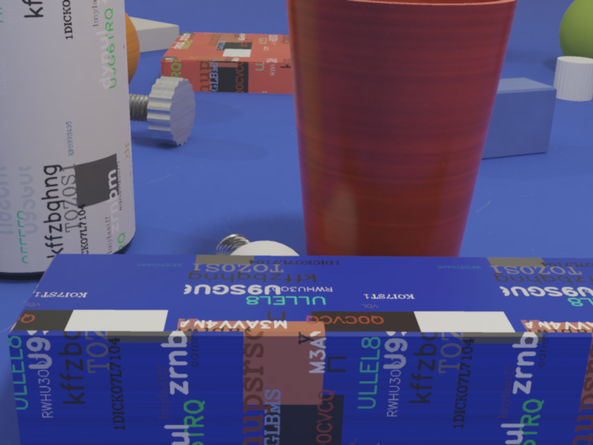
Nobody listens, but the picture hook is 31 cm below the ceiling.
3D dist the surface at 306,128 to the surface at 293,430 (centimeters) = 10
